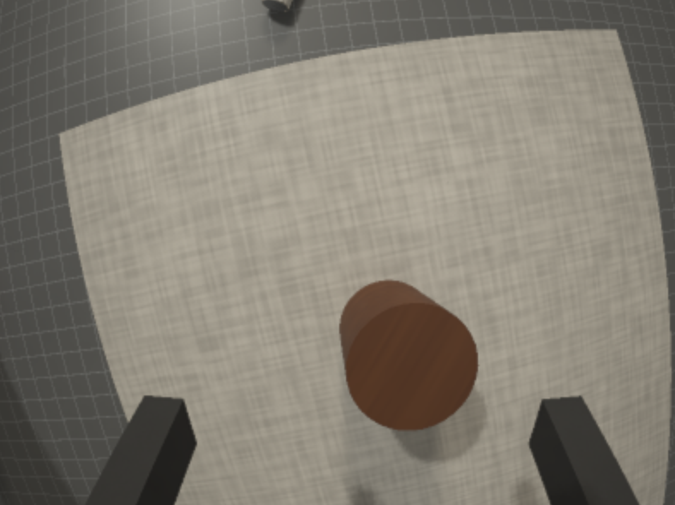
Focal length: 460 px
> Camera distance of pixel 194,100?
about 0.27 m
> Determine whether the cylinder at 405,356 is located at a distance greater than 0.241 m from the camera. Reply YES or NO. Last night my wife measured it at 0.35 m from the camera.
YES
